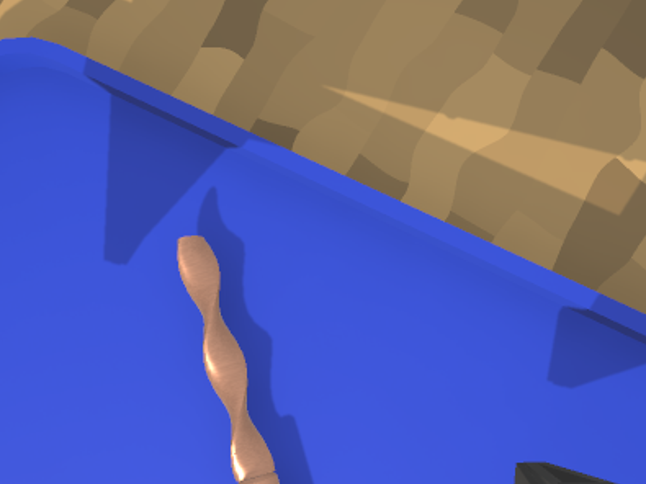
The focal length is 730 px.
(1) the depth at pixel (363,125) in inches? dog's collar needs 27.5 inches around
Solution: 6.2
